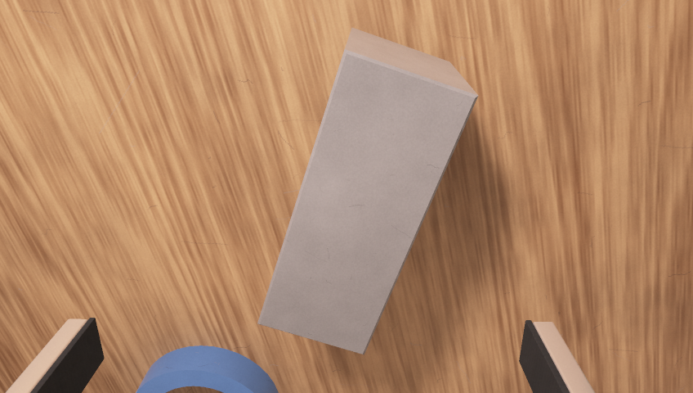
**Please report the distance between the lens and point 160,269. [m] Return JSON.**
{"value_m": 0.337}

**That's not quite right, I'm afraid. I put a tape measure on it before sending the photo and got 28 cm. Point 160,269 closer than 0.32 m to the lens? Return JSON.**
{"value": true}

